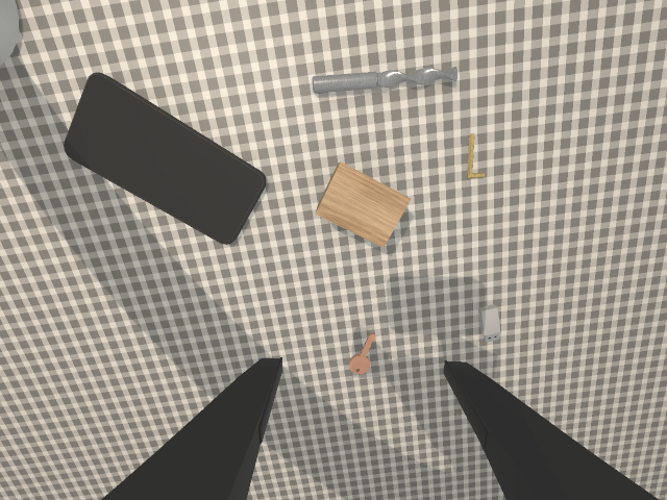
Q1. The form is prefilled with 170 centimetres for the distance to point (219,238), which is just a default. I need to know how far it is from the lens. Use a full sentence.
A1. In camera coordinates, point (219,238) has a depth of 25.1 centimetres.

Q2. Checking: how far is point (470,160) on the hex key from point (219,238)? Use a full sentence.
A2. As the crow flies, point (470,160) on the hex key to point (219,238) is 22.7 centimetres.

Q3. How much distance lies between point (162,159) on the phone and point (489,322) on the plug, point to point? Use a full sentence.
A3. In the real scene, point (162,159) on the phone and point (489,322) on the plug are separated by 33.1 centimetres, point to point.

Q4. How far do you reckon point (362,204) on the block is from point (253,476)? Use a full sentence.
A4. The Euclidean distance from point (362,204) on the block to point (253,476) measures 34.8 centimetres.

